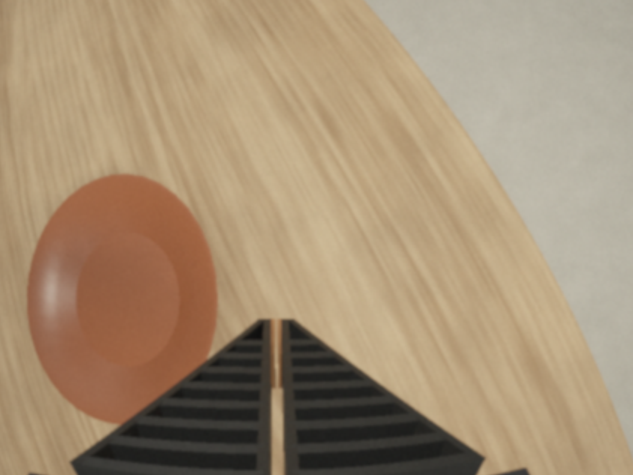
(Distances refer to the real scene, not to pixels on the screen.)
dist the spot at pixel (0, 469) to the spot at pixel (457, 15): 135.7 centimetres
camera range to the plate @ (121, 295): 22.9 centimetres
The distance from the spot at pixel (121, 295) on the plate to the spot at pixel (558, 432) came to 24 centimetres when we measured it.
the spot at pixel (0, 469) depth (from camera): 23.8 centimetres
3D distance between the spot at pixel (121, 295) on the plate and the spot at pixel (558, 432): 24 centimetres
